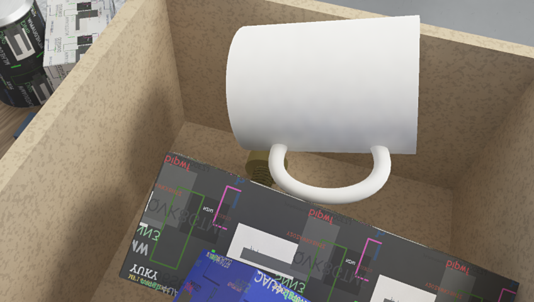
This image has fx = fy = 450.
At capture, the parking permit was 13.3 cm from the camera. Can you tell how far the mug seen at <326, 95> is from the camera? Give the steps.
Real size ≈ 11.2 cm
Edge pixels: (230, 119), (417, 107)
Size in pixels = √((417 − 230)² + (119 − 107)²) = 187 px
Distance from the camera = focal length × real size / size in pixels = 450 × 11.2 / 187 = 27.0 cm
